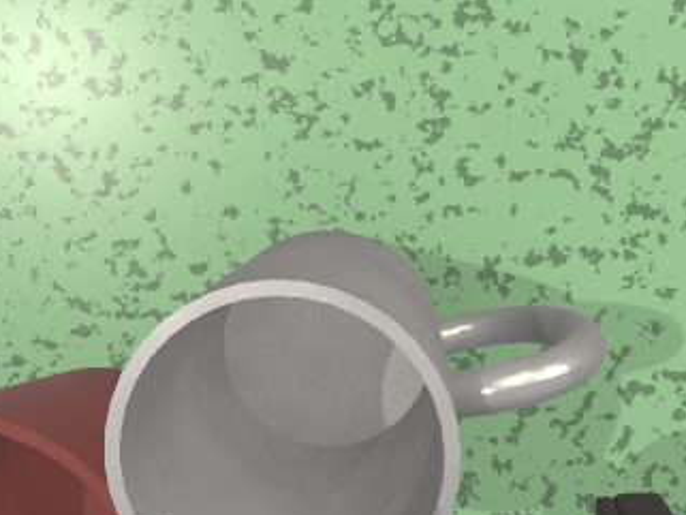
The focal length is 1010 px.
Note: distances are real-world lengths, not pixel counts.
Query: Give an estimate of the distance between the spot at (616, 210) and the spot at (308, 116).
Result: roughly 93 mm
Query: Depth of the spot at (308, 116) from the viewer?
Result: roughly 296 mm
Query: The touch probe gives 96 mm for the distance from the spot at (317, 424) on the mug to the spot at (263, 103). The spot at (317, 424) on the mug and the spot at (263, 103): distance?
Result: 96 mm
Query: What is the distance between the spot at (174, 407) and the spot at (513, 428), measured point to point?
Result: roughly 114 mm
